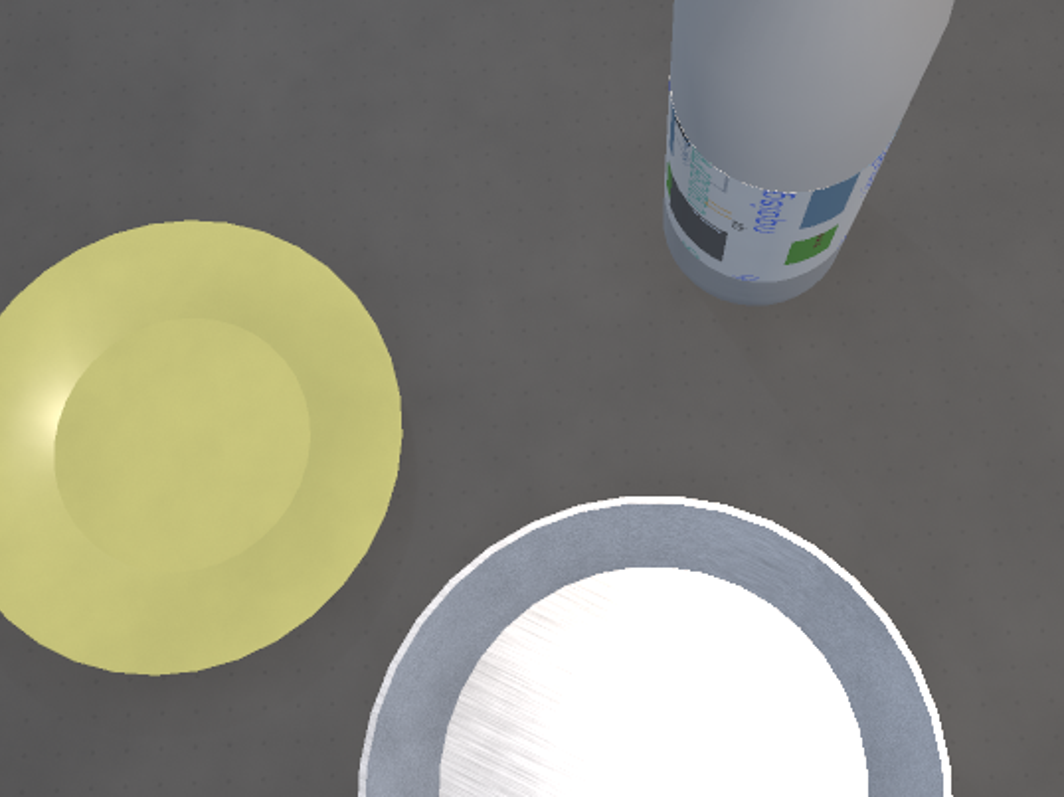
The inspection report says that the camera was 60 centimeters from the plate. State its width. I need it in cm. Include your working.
Depth = 60.0 cm, as given
Opposite edges: (4, 616), (339, 281)
Size in the image = sqrt((339 - 4)^2 + (616 - 281)^2) = 474 px
Focal length ≈ 1320 px
True size = depth * size in the image / focal length = 60.0 * 474 / 1320 = 21.5 cm
